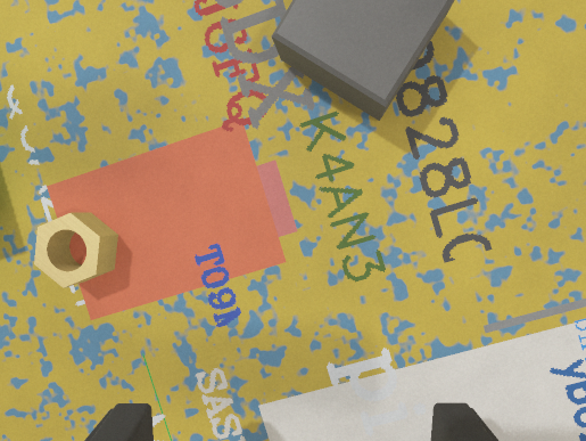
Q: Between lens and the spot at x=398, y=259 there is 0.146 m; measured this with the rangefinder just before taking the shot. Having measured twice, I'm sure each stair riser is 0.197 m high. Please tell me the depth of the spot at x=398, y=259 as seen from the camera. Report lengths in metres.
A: 0.146
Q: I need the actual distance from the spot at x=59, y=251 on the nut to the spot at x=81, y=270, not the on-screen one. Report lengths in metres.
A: 0.015
